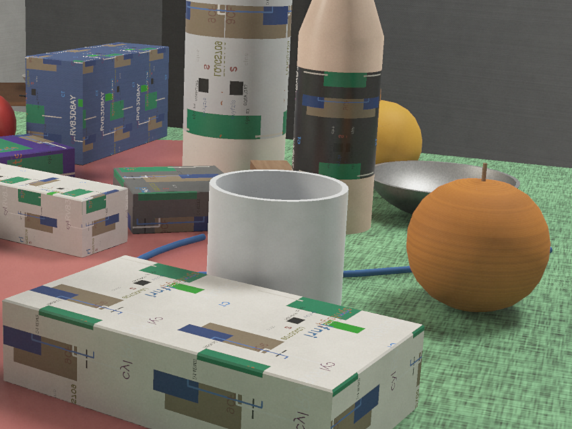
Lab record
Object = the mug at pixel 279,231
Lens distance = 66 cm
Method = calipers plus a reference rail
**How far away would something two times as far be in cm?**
132 cm.

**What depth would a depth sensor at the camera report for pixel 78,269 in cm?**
83.9 cm.

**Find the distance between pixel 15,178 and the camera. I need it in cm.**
91.7 cm.

